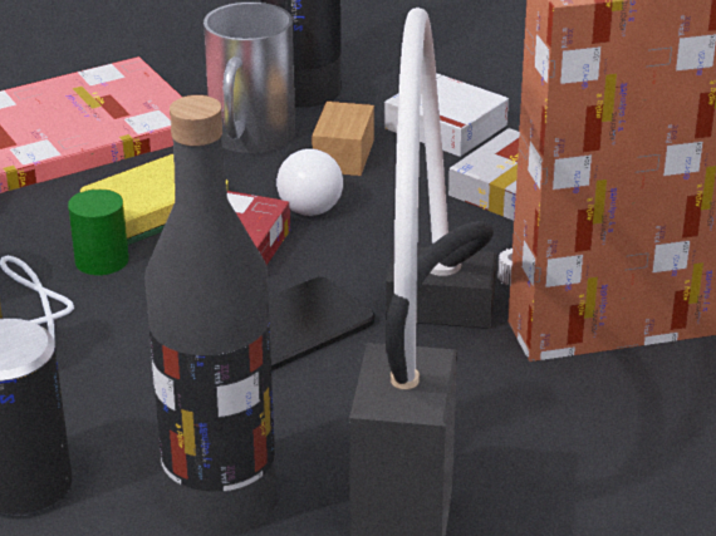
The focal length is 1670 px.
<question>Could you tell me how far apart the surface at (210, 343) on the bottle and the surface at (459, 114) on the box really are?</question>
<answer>58 centimeters</answer>
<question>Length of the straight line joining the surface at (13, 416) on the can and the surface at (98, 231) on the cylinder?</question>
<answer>30.1 centimeters</answer>
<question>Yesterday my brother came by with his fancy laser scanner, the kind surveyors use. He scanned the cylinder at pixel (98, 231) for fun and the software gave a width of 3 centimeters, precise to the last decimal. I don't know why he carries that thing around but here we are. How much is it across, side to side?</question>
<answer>3 centimeters</answer>
